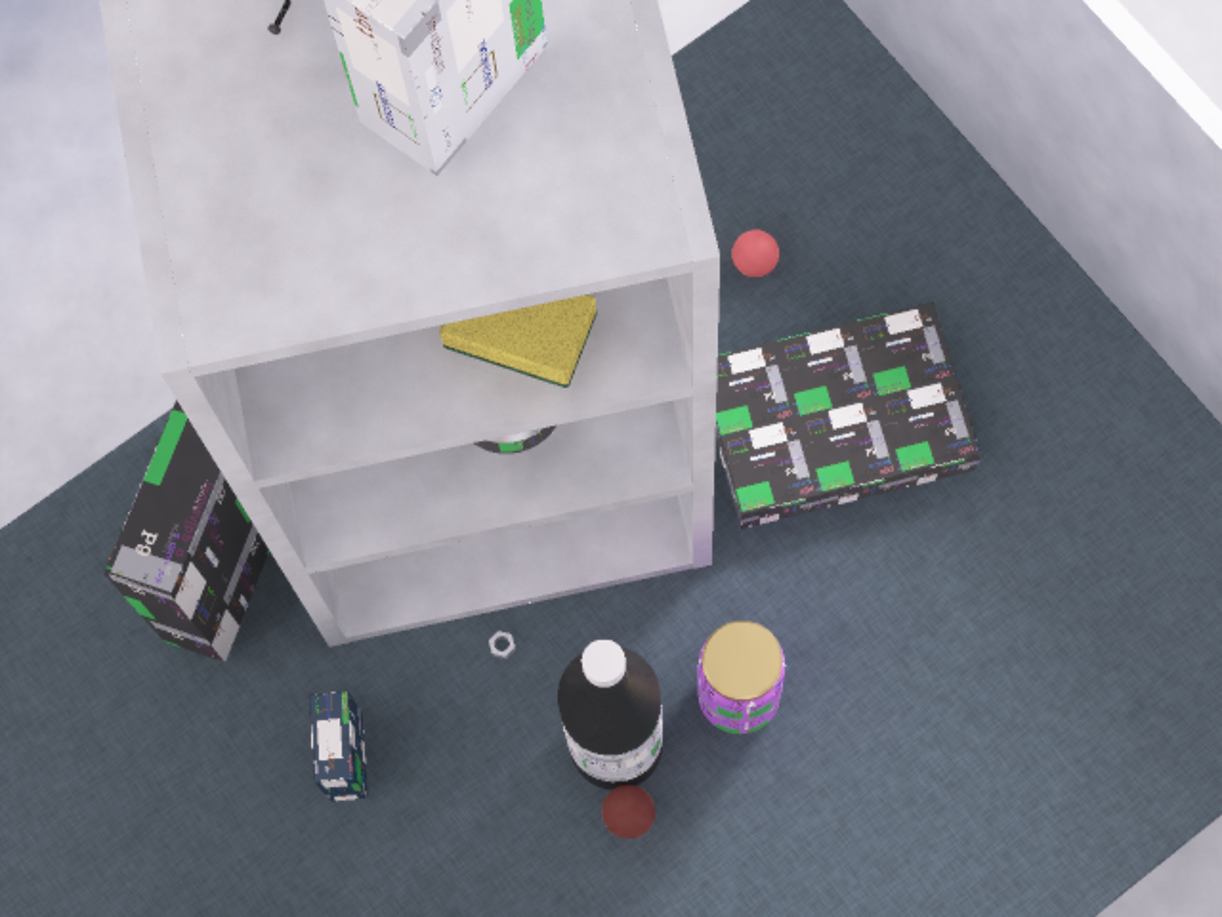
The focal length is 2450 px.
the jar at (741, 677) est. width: 0.2 ft
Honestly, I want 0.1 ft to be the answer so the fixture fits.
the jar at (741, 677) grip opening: 0.2 ft
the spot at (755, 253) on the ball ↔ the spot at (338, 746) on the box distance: 1.8 ft
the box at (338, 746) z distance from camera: 6.2 ft
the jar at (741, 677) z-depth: 6.1 ft
